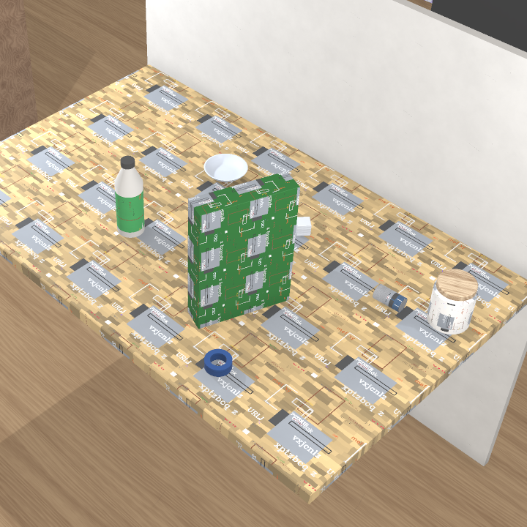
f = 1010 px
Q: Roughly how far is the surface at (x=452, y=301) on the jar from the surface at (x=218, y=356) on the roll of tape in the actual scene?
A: 0.46 metres
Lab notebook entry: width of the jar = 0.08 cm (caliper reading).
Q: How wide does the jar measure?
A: About 0.08 metres, going by the photo. Is 0.08 cm a typo?
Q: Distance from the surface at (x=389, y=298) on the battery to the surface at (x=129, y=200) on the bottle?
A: 0.57 metres
